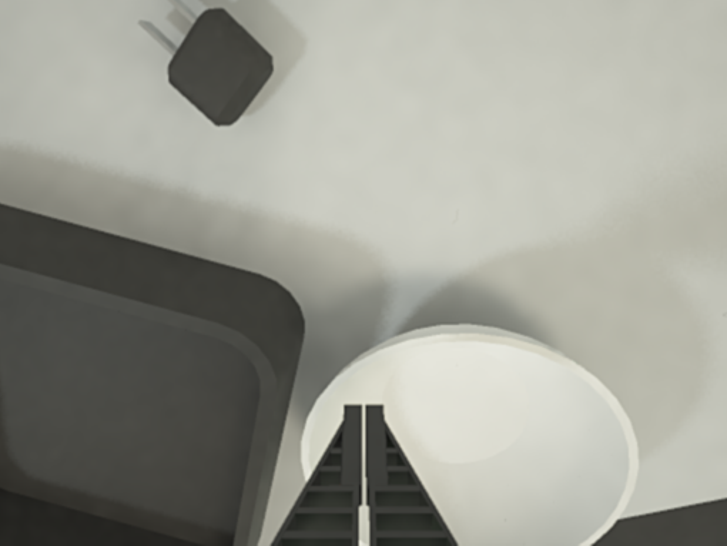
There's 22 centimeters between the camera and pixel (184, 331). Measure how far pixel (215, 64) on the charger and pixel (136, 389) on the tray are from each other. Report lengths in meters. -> about 0.18 m
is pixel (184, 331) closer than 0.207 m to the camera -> no
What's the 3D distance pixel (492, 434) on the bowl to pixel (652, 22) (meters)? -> about 0.187 m
